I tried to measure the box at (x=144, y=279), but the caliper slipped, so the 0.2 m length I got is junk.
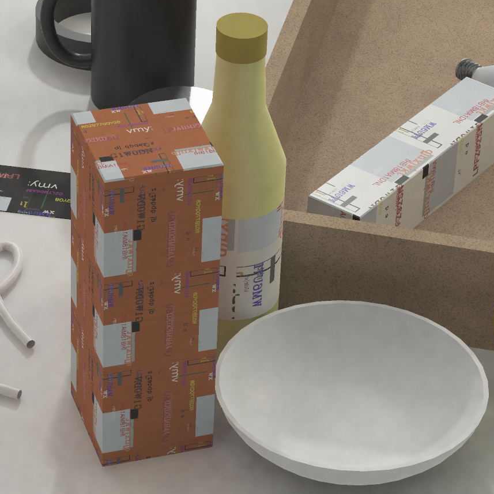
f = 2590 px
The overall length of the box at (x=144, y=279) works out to 0.22 m.
